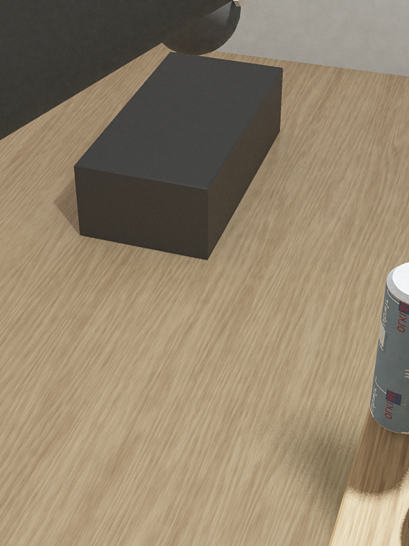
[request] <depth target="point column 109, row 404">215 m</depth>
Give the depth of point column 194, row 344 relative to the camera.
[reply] approximately 230 centimetres
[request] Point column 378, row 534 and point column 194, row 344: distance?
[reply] approximately 158 centimetres
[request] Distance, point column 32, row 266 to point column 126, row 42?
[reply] approximately 228 centimetres
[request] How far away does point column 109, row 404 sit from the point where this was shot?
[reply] Roughly 215 centimetres. The 215 m figure must have the wrong number or unit.
